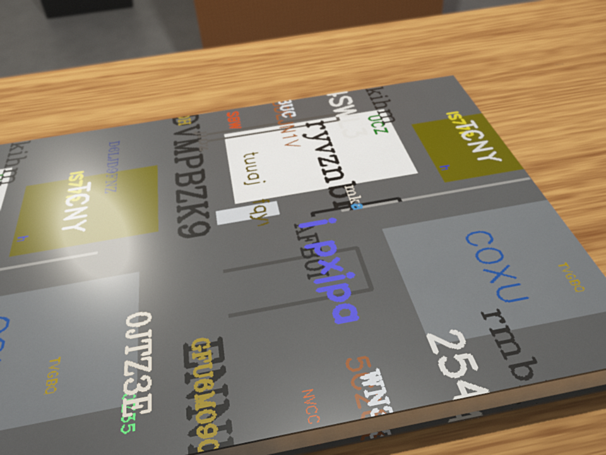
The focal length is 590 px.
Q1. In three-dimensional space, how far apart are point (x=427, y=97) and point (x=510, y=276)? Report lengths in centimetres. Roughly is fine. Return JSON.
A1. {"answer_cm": 11}

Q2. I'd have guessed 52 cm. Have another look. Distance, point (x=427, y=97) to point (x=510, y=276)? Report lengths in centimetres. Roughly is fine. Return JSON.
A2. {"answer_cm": 11}

